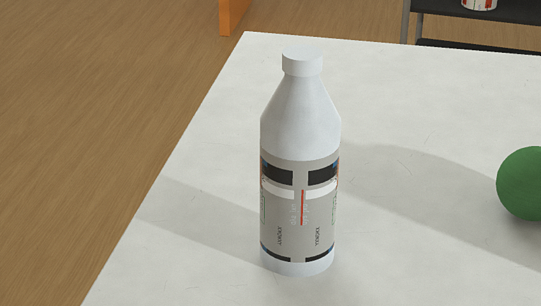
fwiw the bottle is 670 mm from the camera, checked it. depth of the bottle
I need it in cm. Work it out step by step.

Distance = 67.0 cm (given)
There's nothing to calculate: the depth is 67.0 cm.
